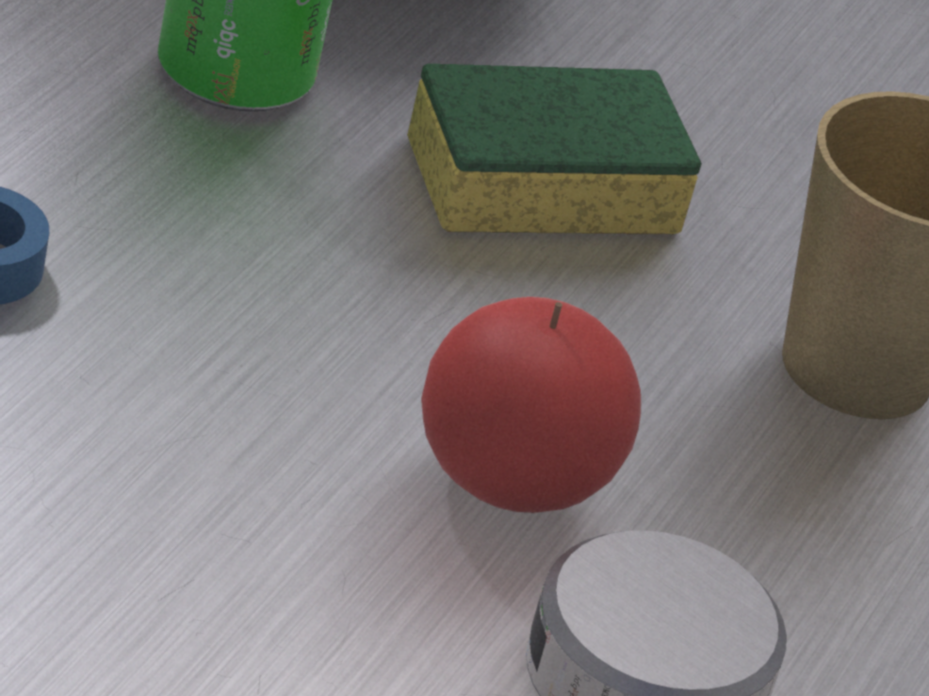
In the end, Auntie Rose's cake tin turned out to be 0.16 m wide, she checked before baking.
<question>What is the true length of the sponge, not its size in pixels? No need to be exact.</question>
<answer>0.12 m</answer>
